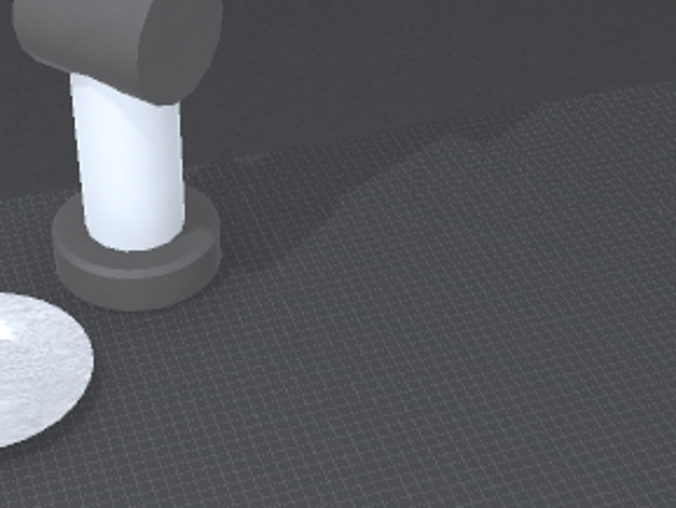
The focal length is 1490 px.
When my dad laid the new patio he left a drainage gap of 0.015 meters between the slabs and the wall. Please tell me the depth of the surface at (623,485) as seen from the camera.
0.86 meters
